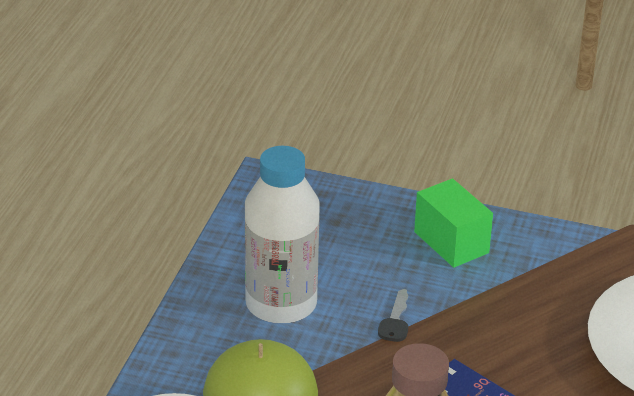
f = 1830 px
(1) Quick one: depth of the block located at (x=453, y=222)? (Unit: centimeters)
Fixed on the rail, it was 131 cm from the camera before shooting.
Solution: 131 cm
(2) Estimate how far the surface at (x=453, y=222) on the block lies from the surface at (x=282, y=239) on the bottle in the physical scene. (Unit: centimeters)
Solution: around 14.5 cm
